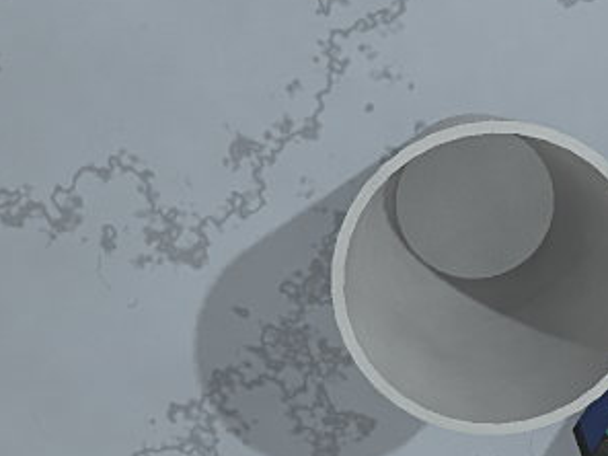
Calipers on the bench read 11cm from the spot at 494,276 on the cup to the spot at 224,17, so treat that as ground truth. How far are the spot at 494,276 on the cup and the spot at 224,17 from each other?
11cm
